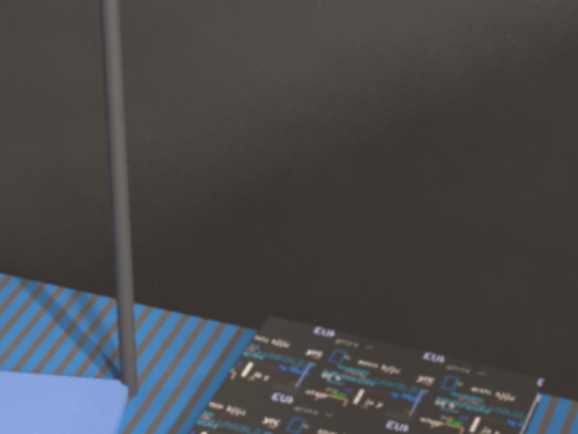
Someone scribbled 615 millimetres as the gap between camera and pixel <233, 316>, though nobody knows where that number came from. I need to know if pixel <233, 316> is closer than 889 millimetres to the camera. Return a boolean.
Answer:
false
